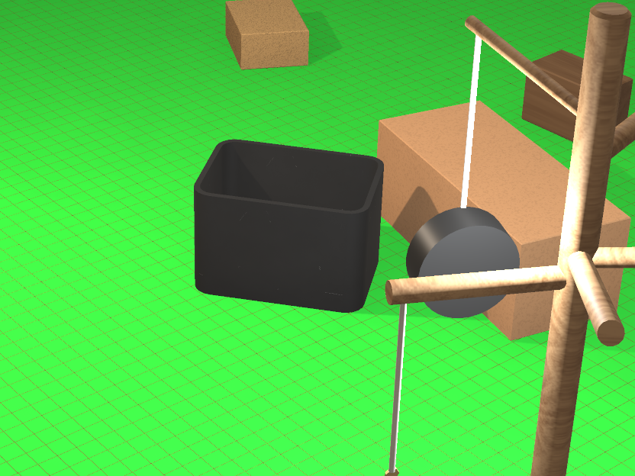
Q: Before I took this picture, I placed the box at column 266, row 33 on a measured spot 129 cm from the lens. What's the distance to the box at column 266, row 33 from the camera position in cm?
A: 129 centimetres
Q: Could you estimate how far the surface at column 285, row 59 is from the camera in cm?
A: 130.5 centimetres
